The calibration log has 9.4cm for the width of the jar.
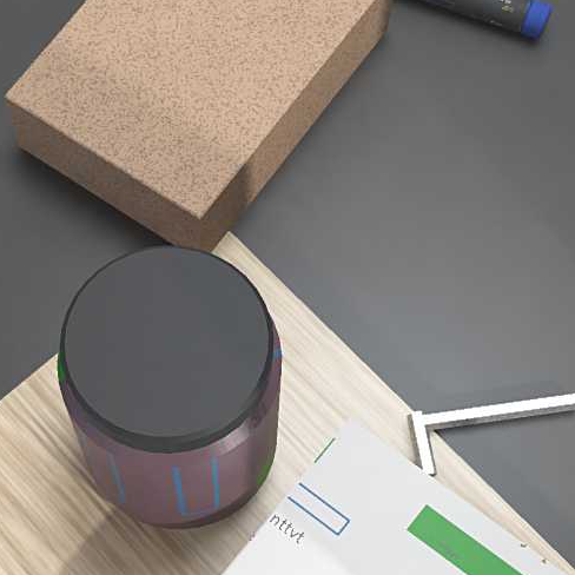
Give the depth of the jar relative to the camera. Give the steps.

Physical size = 9.4 cm (your figure)
Edge pixels: (60, 387), (279, 387)
Apparent size = 279 - 60 = 219 px
Focal length: about 1370 px
Depth = focal length * physical size / apparent size = 1370 * 9.4 / 219 = 58.8 cm
